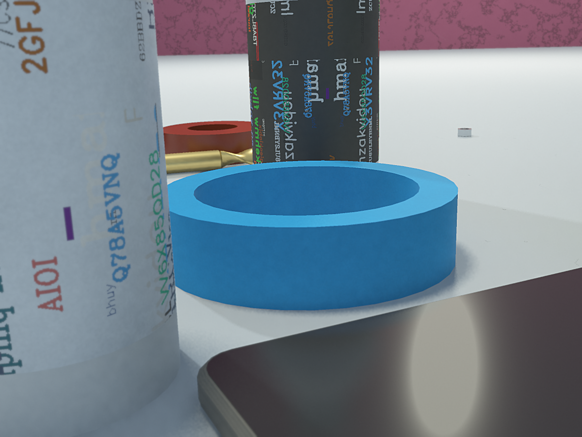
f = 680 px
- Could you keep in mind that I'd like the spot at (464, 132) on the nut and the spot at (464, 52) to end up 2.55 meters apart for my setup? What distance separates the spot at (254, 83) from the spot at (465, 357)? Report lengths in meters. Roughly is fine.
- approx 0.2 meters
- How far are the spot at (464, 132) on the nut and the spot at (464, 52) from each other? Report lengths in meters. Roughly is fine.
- Straight line: 2.1 meters.
